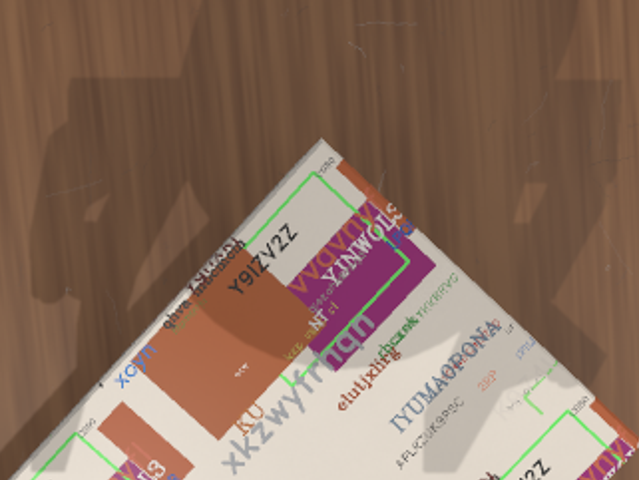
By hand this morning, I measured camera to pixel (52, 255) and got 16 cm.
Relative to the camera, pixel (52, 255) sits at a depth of 16 cm.
